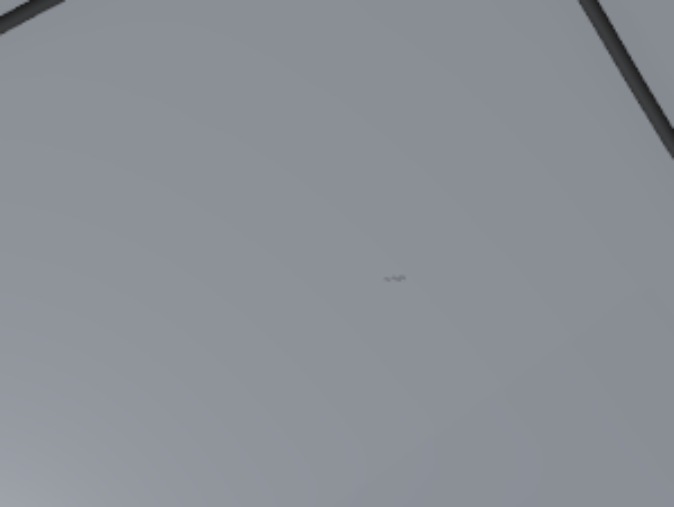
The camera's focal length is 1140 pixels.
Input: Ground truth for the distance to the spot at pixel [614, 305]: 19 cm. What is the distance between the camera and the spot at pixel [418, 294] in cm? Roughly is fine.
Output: 19 cm
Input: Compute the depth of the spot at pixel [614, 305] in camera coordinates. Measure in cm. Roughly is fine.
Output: 19 cm
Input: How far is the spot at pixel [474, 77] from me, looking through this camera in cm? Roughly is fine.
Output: 18 cm
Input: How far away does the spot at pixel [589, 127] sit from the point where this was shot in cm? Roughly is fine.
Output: 18 cm
